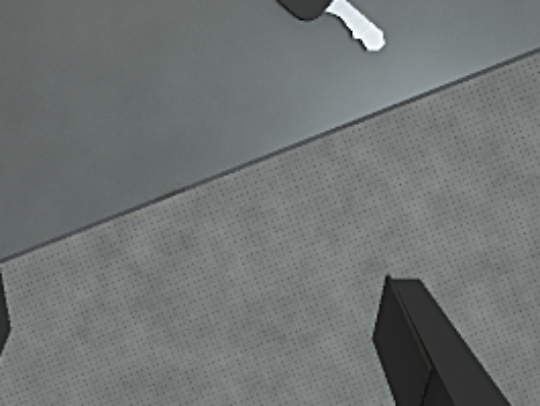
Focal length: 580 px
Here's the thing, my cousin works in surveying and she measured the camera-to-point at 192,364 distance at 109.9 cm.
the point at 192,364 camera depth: 109.9 cm
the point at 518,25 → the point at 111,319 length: 95.3 cm
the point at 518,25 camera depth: 26.5 cm
